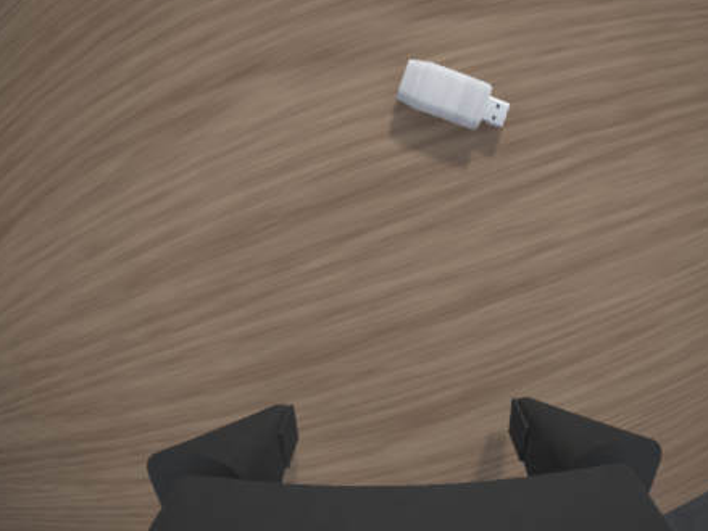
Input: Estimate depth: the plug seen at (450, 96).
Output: 11.1 cm
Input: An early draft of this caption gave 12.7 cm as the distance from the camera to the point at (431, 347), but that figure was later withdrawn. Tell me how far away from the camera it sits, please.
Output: 14 cm
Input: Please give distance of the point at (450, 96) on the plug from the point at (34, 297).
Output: 18 cm
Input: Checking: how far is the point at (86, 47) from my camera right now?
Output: 12.1 cm
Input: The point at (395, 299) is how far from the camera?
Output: 13.6 cm
